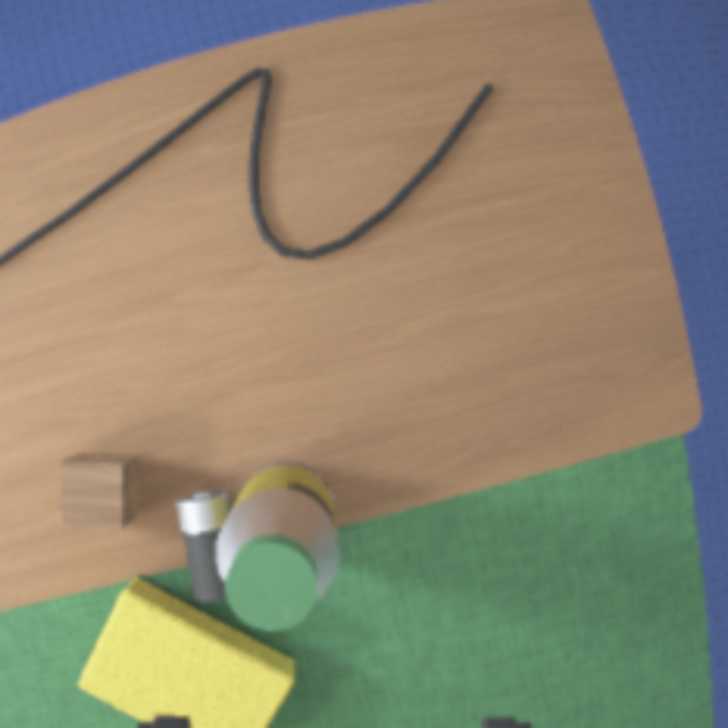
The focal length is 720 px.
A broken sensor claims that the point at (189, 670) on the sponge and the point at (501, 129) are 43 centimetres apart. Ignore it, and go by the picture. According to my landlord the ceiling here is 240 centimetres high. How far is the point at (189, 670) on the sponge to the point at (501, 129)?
31.5 centimetres
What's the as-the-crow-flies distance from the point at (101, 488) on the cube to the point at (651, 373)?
28.5 centimetres
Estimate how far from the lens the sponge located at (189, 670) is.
32 centimetres
